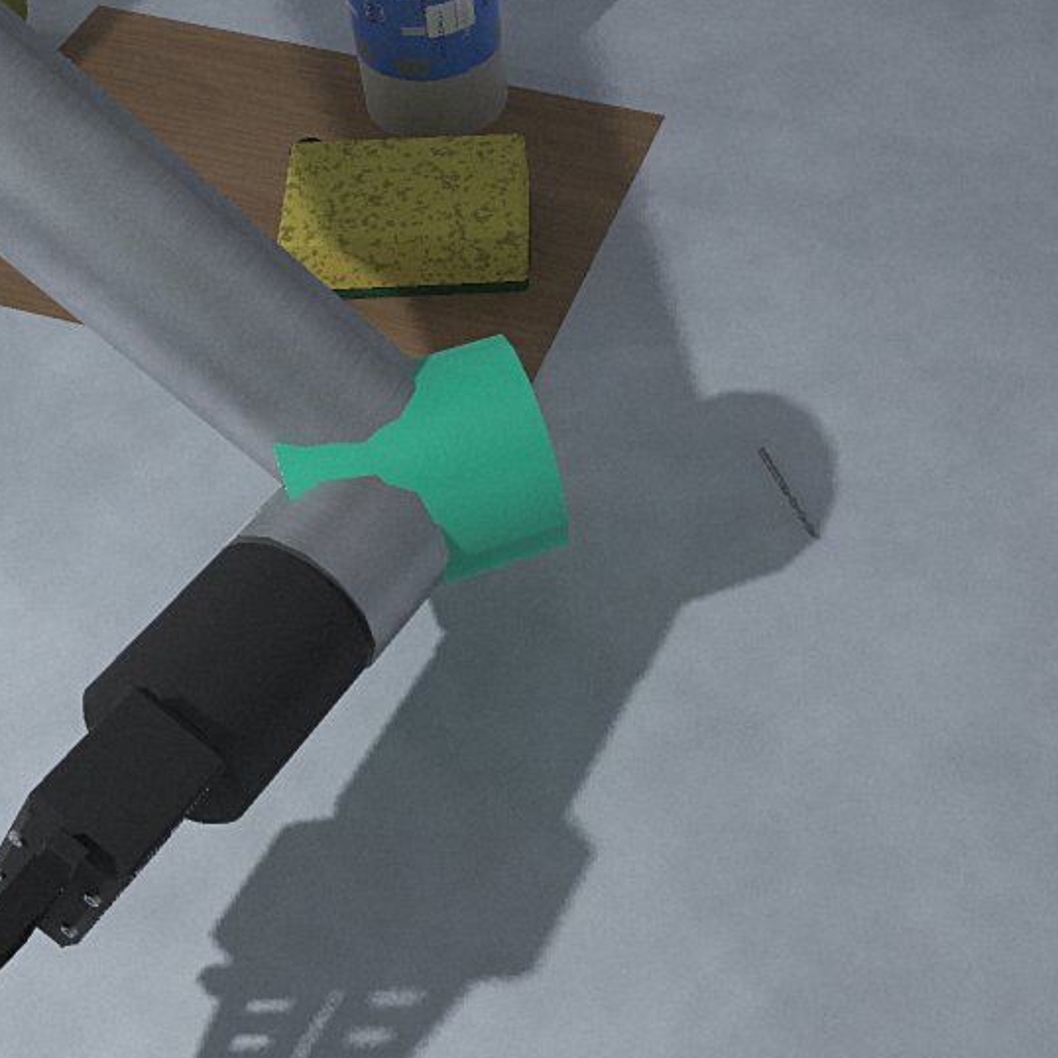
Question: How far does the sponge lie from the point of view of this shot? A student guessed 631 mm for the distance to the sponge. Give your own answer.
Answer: Approx. 790 mm

